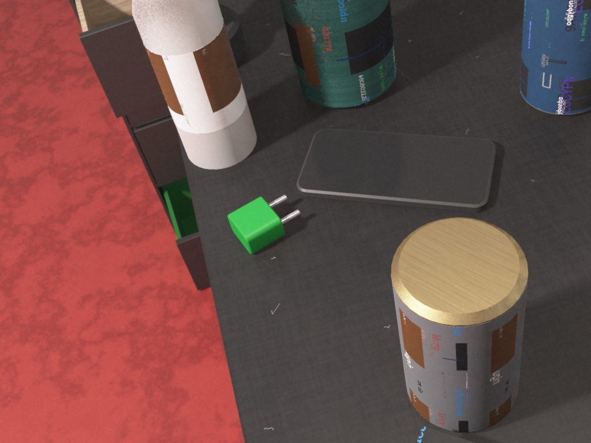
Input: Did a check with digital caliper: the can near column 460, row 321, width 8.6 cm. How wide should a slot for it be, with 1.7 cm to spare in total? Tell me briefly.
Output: It works out to 10.3 cm.
